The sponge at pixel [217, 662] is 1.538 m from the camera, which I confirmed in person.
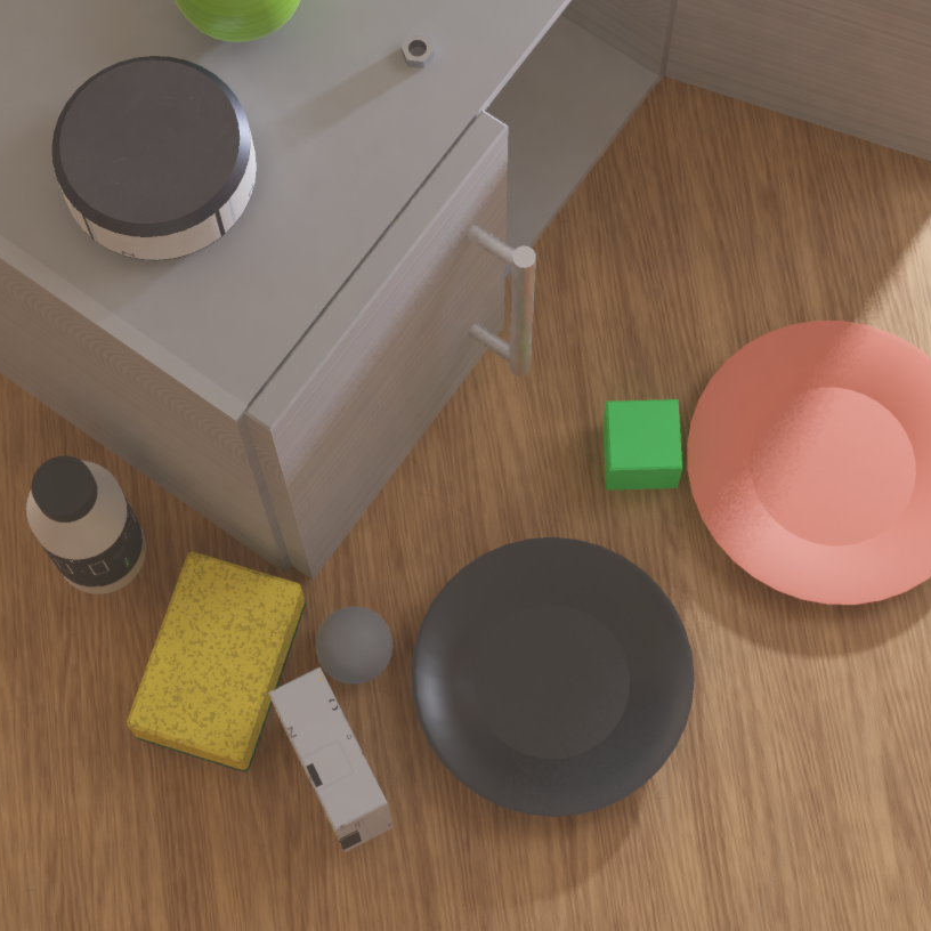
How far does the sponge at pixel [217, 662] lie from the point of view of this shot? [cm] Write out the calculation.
Distance = 153.8 cm (given)
There's nothing to calculate: the depth is 153.8 cm.
